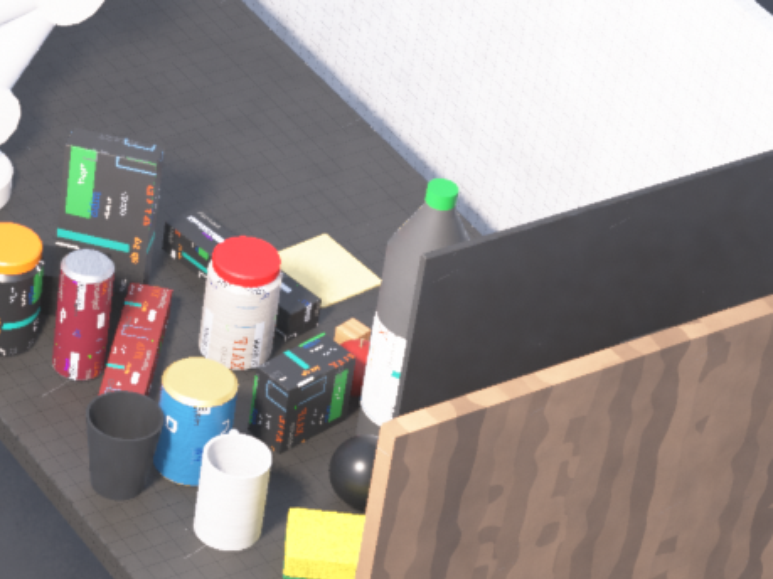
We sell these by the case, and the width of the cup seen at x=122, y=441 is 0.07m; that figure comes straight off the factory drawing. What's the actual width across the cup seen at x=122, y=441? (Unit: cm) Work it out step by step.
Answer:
Physical size ≈ 7.0 cm (as stated)
Answer: 7.0 cm
